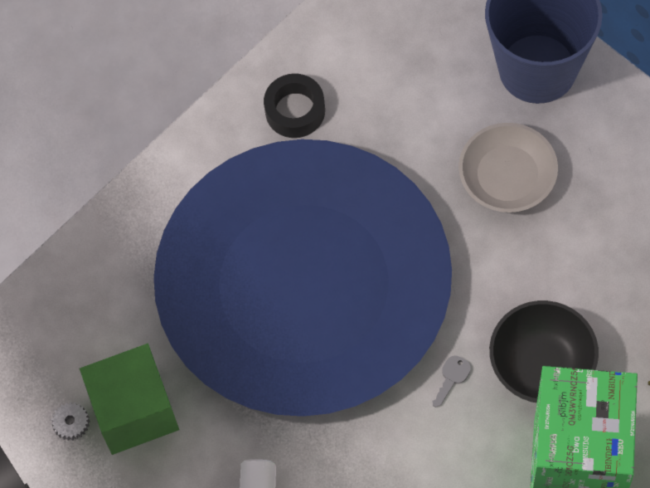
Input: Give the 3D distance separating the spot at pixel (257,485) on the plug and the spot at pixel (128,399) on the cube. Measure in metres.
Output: The distance is about 0.11 m.
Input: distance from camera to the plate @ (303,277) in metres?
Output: Maybe 1.6 m.
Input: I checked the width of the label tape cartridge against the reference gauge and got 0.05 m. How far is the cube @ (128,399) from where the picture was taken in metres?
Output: Estimated at 1.51 m.
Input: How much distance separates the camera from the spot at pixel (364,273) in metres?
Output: Maybe 1.6 m.
